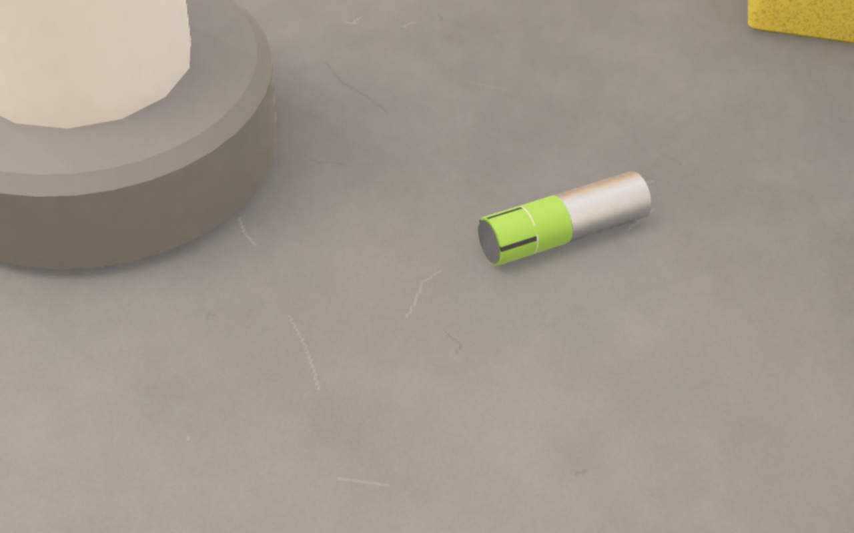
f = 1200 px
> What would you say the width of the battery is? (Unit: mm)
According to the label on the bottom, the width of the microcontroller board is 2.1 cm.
14 millimeters
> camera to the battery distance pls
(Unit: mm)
338 millimeters
